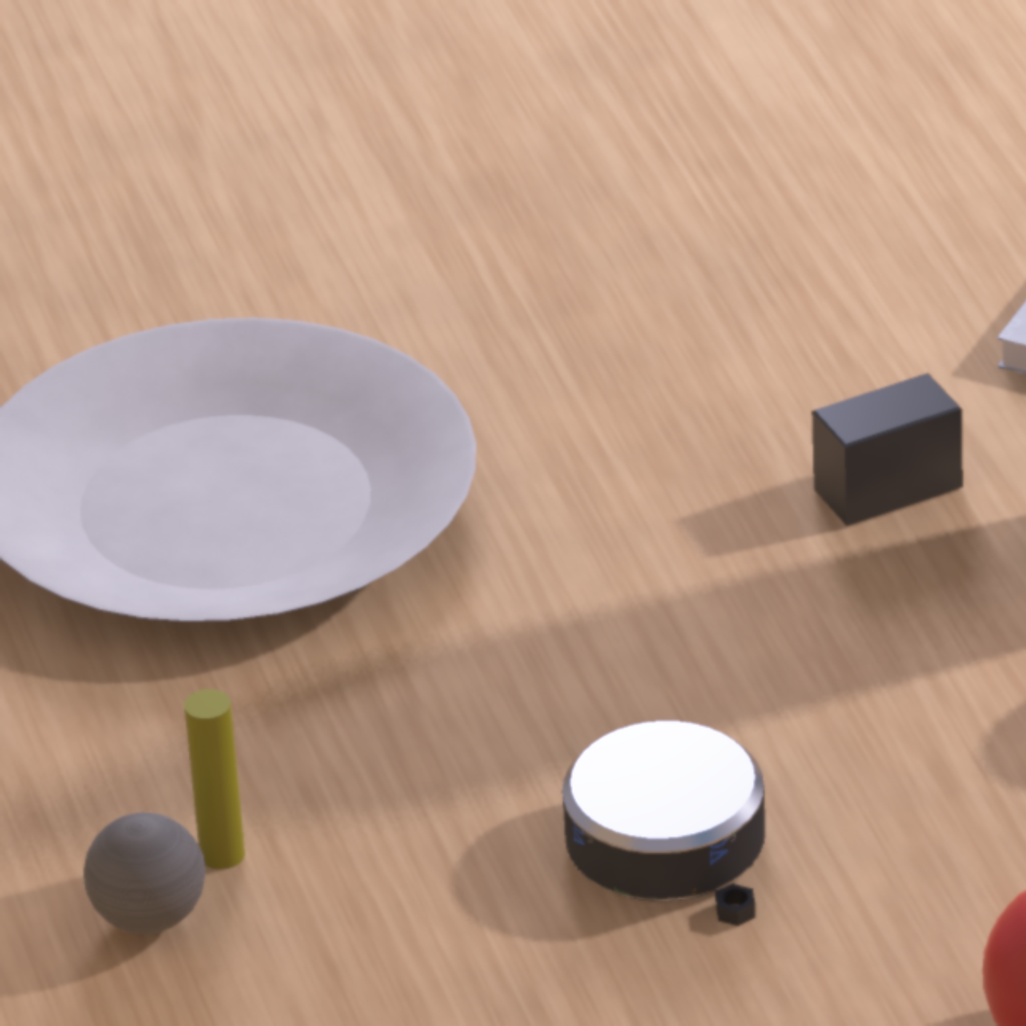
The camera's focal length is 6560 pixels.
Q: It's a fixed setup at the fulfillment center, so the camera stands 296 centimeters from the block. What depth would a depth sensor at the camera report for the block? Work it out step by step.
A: Depth = 296.0 cm (as stated)
Answer: 296.0 cm
